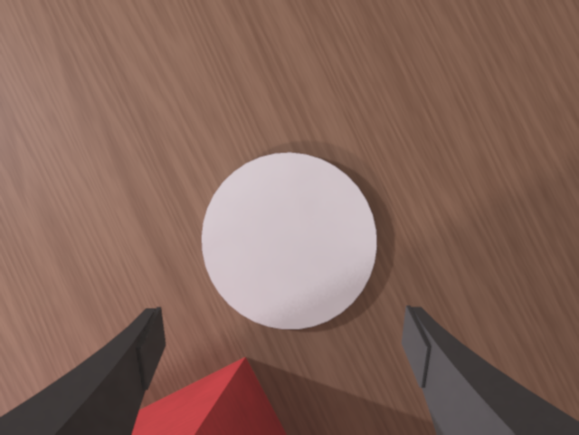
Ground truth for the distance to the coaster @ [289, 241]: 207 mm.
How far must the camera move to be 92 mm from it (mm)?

That would be 115 mm.

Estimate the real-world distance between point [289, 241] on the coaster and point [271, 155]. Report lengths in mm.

Straight line: 44 mm.

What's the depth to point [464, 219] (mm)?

The depth is 199 mm.

